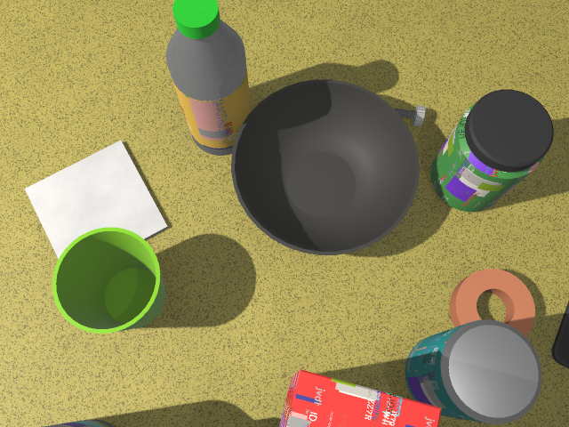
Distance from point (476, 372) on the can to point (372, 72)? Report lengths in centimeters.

31.5

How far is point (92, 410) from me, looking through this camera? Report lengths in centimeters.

48.4

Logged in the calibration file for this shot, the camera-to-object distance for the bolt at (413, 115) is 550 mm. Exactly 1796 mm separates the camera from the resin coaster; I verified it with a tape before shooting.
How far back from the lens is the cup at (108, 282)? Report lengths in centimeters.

51

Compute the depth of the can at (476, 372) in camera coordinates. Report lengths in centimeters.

37.7

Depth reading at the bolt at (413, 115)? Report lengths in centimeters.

55

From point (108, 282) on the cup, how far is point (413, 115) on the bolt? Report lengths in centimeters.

31.7

